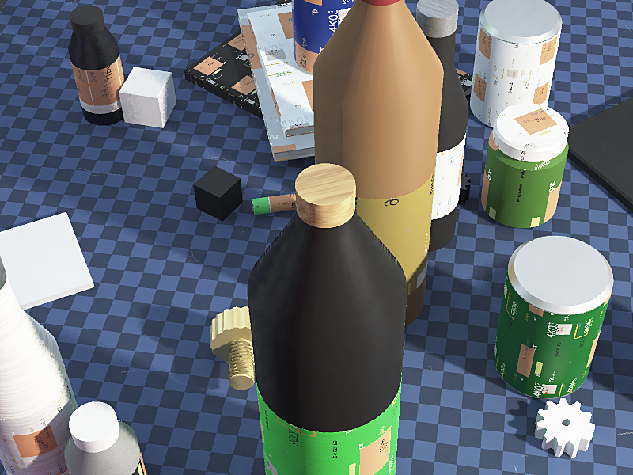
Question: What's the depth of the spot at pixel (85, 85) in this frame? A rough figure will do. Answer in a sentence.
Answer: I'd estimate 39 inches.

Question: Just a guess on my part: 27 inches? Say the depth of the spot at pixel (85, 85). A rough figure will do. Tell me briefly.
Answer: Maybe 39 inches.

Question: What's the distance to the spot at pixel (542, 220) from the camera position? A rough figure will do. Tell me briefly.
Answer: Maybe 36 inches.

